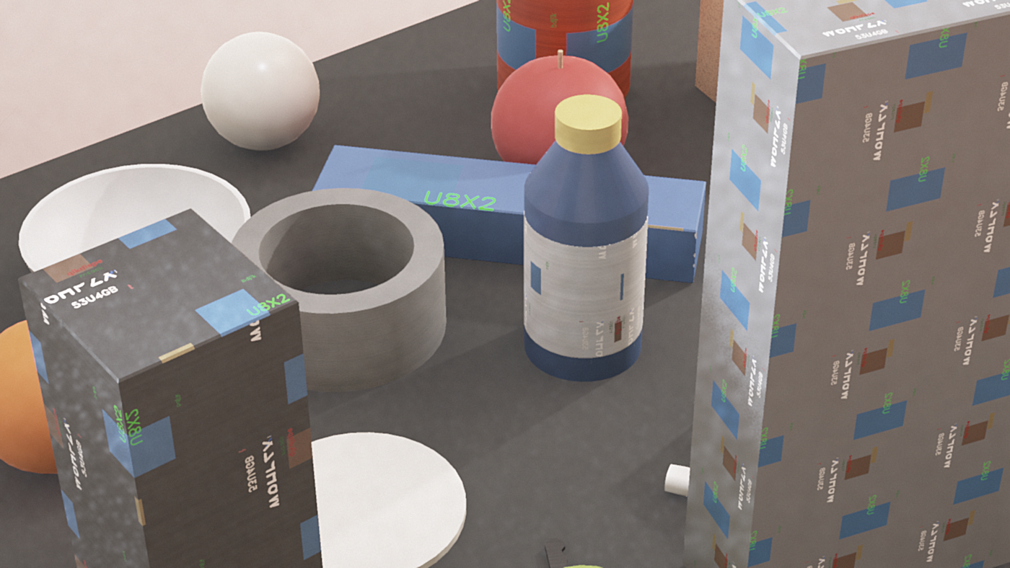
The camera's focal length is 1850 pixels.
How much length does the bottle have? ~14.2 cm.
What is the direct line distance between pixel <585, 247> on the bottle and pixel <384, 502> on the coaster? ~14.7 cm.
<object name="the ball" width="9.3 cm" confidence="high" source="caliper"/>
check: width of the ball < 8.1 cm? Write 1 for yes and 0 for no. 0
